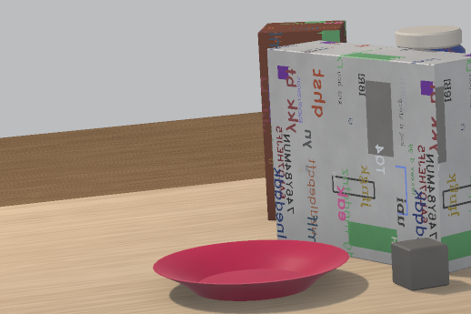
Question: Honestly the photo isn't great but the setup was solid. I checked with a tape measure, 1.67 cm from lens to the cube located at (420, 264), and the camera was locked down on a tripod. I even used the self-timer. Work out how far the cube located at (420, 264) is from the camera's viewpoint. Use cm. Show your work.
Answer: 1.67 cm can't be right, so I'll go by the picture.
Physical size ≈ 4.4 cm
Edges: (391, 265), (448, 263)
Size in pixels = √((448 - 391)² + (265 - 263)²) = 57 px
Focal length ≈ 2180 px
Depth = focal length × physical size / size in pixels = 2180 × 4.4 / 57 = 168.3 cm
